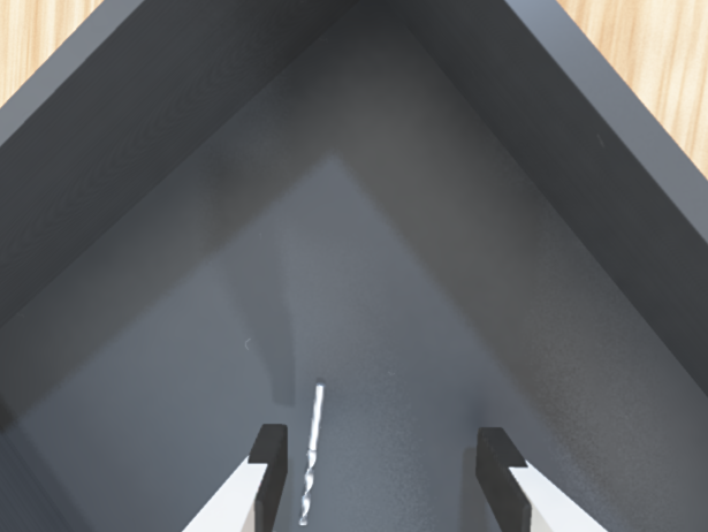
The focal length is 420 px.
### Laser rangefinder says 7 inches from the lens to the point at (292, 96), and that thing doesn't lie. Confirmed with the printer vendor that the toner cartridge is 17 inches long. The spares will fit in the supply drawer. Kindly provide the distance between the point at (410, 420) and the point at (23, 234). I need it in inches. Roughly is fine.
7 inches.

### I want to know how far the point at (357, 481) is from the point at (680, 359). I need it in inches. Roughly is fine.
5 inches.

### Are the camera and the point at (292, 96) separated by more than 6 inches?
Yes.

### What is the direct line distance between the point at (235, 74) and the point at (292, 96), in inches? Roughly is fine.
1 inch.

